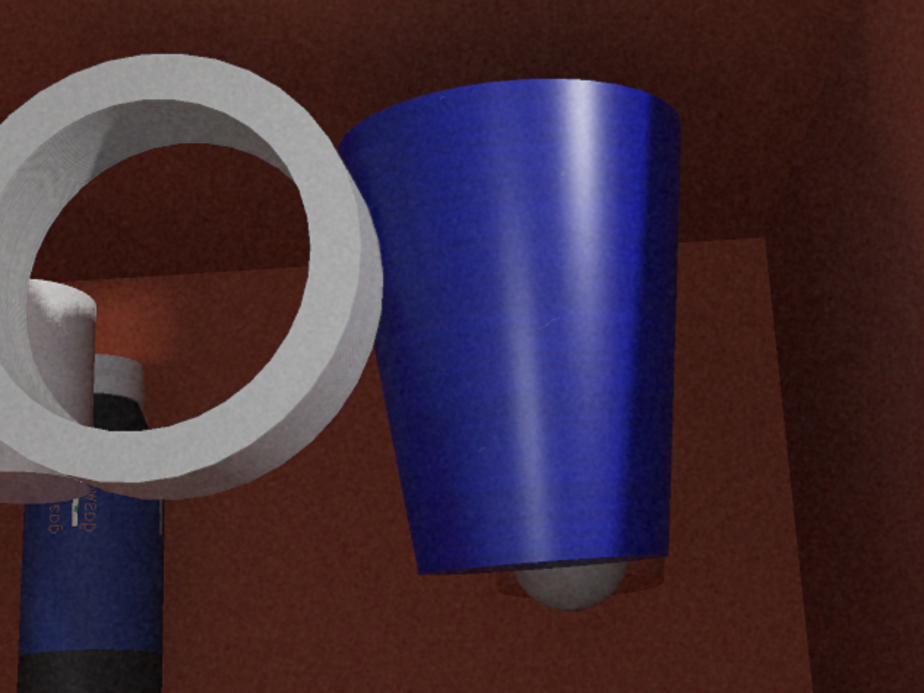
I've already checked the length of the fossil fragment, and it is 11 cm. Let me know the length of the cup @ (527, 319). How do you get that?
Distance ≈ 29.8 cm
Edge pixels: (504, 81), (545, 567)
Size in pixels = √((545 - 504)² + (567 - 81)²) = 488 px
Focal length ≈ 1360 px
True size = distance × size in pixels / focal length = 29.8 × 488 / 1360 = 10.7 cm
